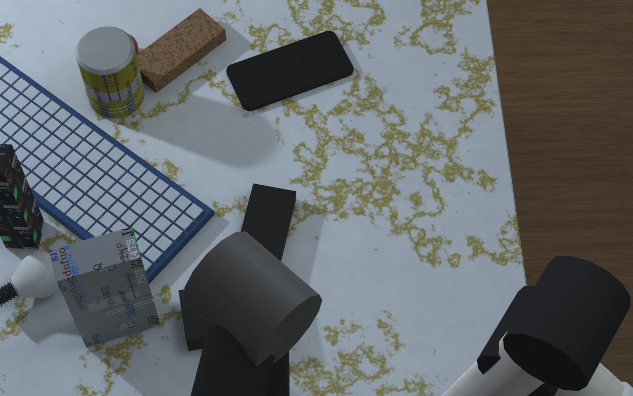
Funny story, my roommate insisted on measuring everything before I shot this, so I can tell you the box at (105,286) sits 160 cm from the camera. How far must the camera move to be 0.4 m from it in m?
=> That would be 1.2 m.
